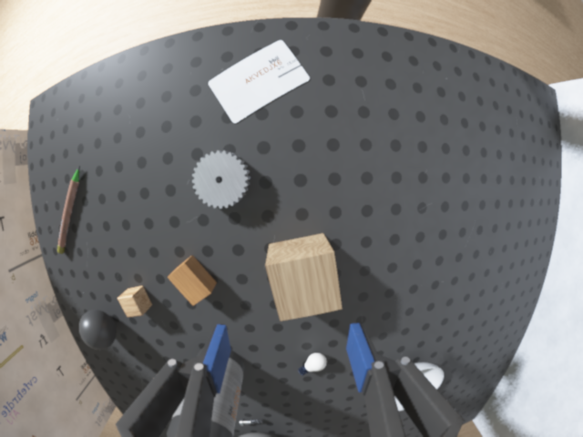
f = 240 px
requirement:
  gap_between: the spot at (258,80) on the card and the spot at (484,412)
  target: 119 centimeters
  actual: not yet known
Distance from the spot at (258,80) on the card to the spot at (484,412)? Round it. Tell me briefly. Roughly 88 centimeters.
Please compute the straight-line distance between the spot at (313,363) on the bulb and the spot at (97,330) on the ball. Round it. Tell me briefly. approx 28 centimeters
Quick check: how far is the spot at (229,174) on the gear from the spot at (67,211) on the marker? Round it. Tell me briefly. About 23 centimeters.
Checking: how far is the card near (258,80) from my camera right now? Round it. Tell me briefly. Depth: 21 centimeters.
